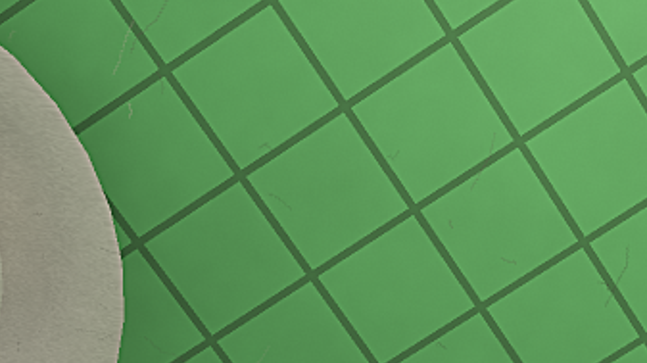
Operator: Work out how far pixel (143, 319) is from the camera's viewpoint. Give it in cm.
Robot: 33.7 cm
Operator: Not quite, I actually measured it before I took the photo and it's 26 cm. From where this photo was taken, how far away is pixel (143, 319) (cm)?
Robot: 26 cm
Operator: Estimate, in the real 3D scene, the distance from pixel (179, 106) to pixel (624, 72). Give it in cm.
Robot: 13 cm
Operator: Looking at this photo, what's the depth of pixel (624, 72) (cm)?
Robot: 23.4 cm
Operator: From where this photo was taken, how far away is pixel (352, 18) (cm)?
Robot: 23.6 cm
